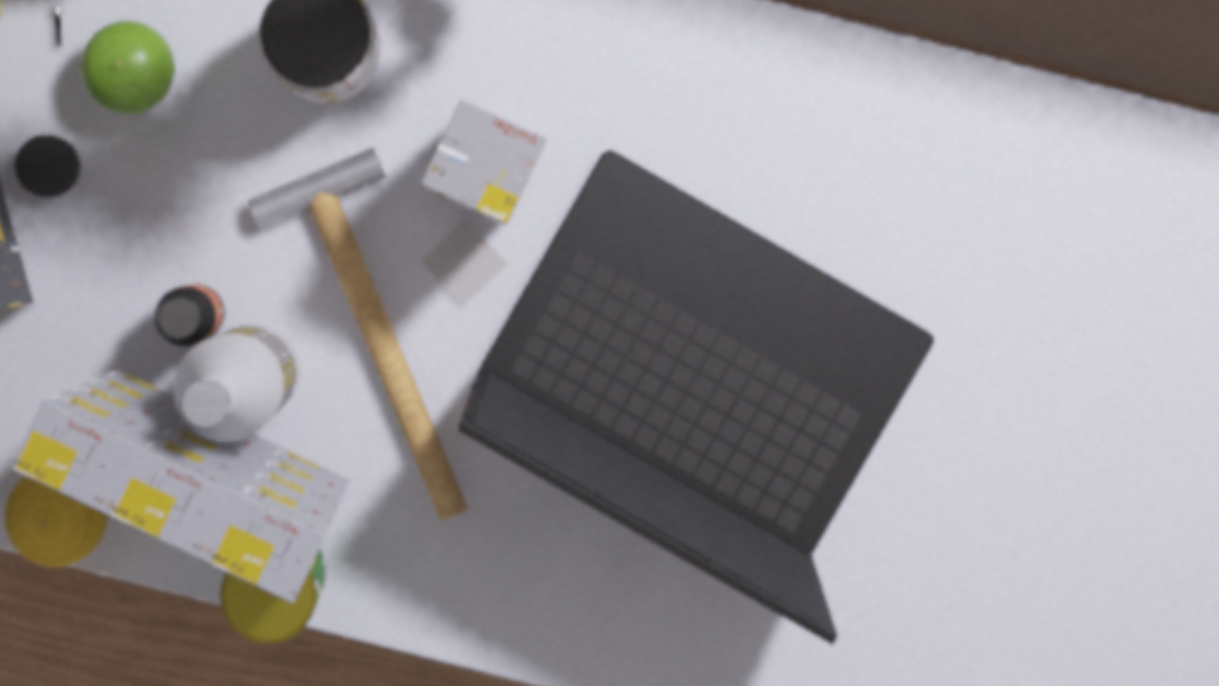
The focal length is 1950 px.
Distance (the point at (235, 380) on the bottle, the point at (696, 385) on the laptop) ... 0.41 m
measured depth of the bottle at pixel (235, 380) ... 1.35 m
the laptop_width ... 0.31 m
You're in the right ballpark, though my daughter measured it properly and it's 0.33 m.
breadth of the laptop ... 0.33 m
